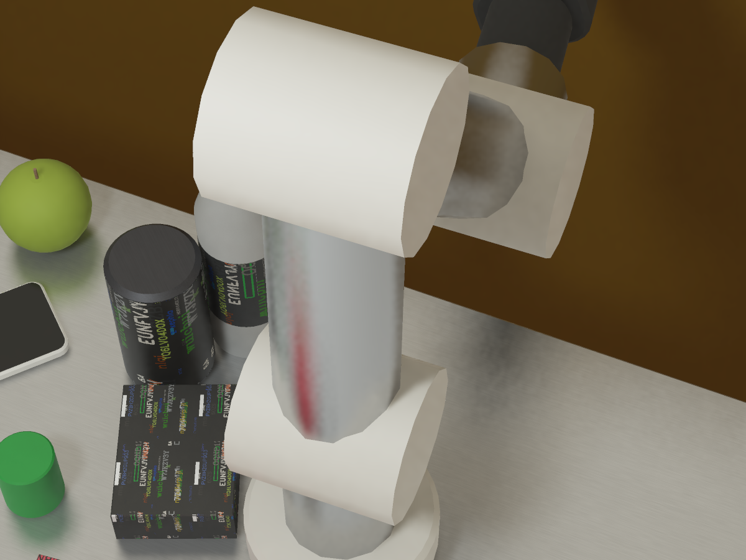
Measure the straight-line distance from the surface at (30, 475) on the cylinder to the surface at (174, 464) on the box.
About 96 millimetres apart.
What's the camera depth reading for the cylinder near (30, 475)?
Looks like 1153 millimetres.
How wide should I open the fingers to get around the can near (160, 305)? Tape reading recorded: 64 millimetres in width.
64 millimetres
